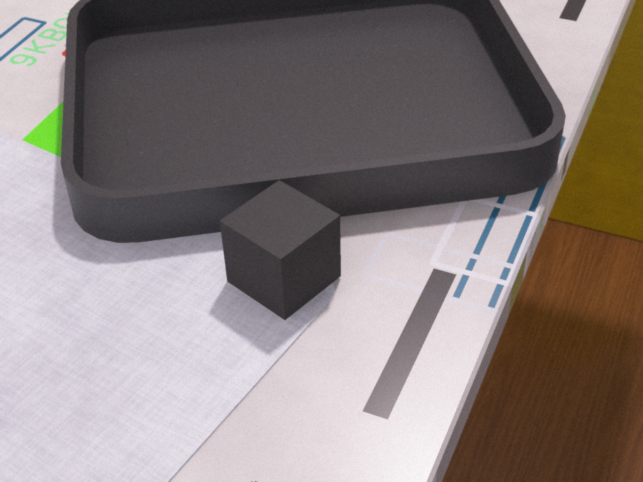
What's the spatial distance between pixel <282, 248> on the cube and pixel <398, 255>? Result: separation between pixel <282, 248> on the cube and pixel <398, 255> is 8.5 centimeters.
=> It comes to 8.5 centimeters.
